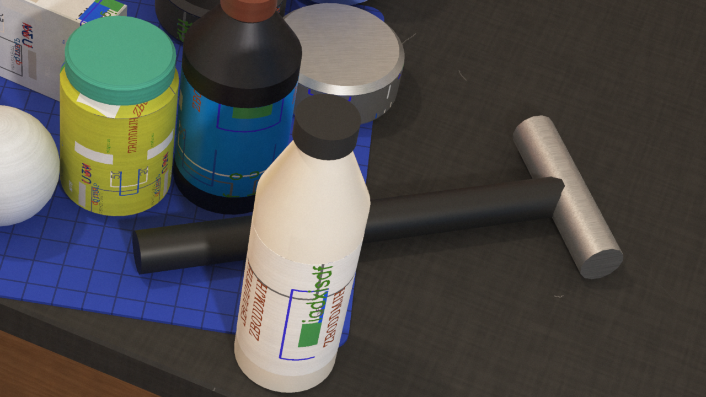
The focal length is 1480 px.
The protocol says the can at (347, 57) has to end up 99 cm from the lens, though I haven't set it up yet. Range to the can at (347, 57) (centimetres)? around 91.6cm
